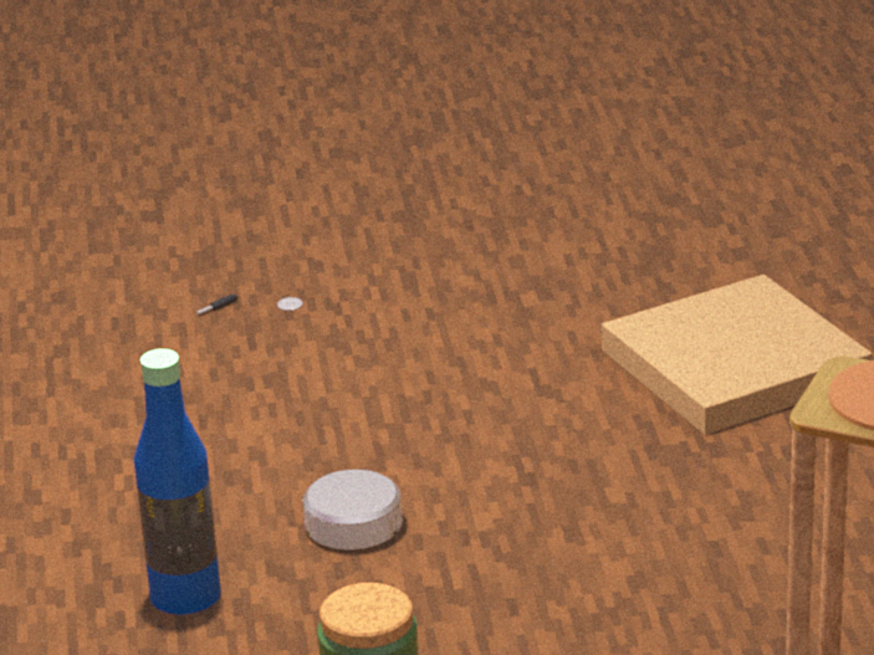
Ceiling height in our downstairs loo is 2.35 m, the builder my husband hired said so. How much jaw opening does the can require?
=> 0.08 m
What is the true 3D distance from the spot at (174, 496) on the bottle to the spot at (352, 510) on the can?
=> 0.19 m
